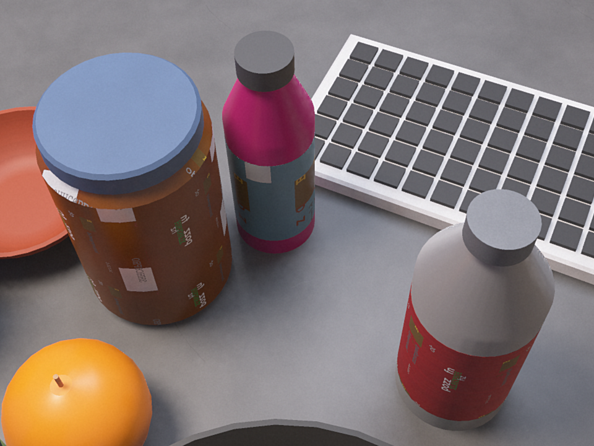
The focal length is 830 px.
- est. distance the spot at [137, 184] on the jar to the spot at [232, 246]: 0.15m
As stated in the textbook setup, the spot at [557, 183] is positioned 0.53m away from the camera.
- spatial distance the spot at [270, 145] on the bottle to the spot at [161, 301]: 0.11m
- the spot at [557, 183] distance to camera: 0.53m
